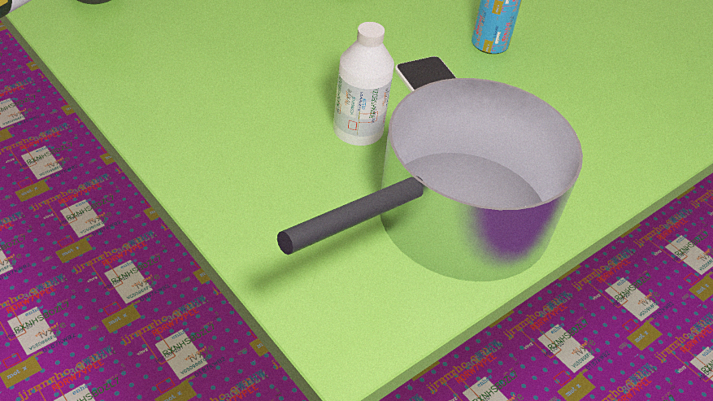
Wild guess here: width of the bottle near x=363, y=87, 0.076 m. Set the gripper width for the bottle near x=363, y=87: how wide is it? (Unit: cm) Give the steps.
Depth ≈ 97.5 cm
Endpoints: (337, 80), (390, 86)
Size in the image = √((390 − 337)² + (86 − 80)²) = 53 px
Focal length ≈ 840 px
Physical size = depth × size in the image / focal length = 97.5 × 53 / 840 = 6.2 cm
